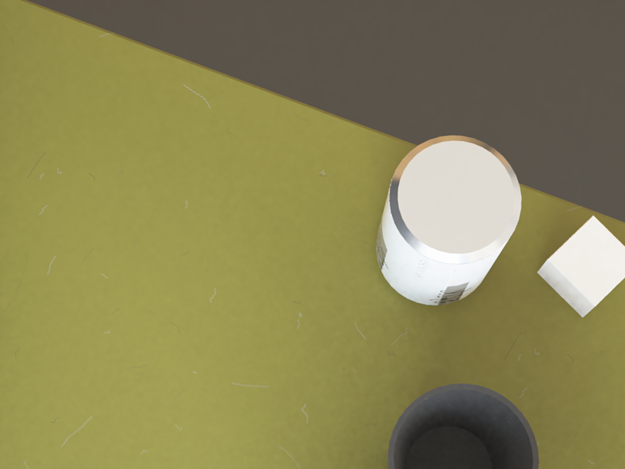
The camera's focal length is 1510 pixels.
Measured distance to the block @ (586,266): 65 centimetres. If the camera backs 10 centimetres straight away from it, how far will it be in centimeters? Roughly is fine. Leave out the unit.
75

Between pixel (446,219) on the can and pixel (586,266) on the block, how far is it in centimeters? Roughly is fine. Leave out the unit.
9

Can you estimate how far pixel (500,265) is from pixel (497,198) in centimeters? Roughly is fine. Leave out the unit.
10

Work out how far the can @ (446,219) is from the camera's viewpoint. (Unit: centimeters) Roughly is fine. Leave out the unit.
58

